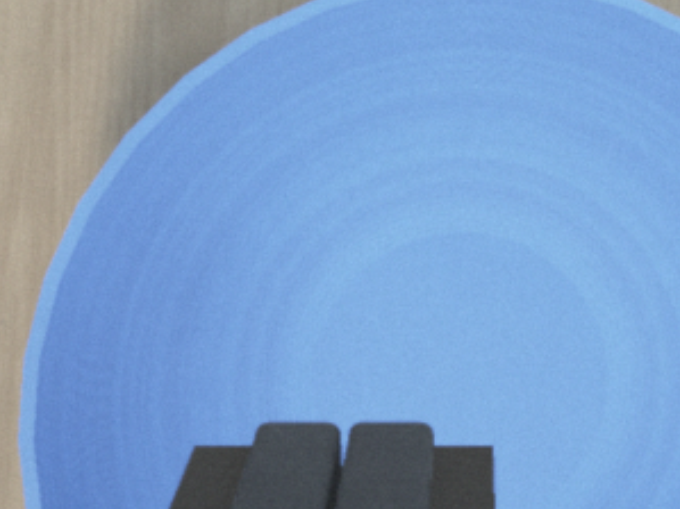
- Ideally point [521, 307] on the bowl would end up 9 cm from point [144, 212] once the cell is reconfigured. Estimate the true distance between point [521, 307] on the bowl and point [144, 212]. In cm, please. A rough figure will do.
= 10
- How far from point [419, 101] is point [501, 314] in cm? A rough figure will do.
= 6
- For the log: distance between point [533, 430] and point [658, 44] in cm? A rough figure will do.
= 11
